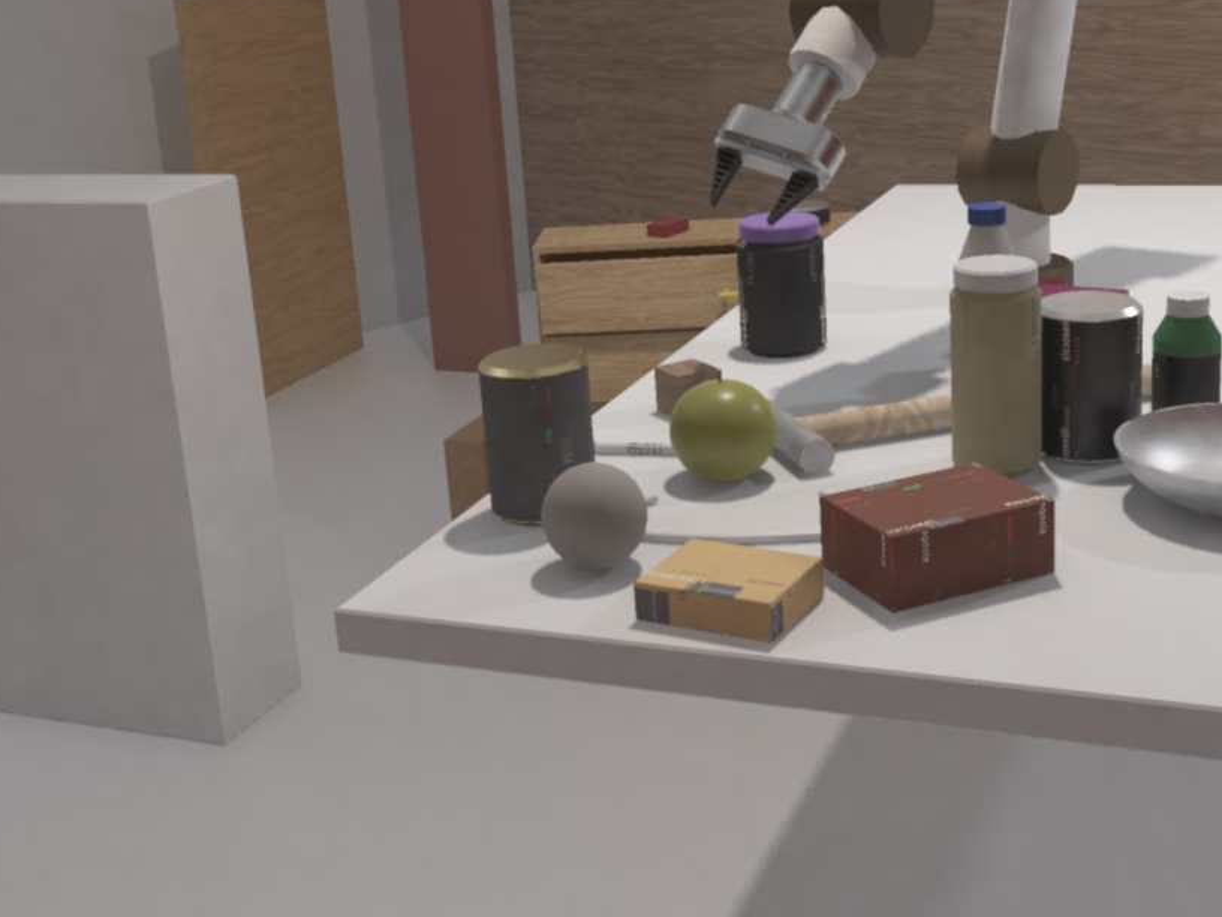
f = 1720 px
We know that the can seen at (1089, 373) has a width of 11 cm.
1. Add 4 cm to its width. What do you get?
15 cm
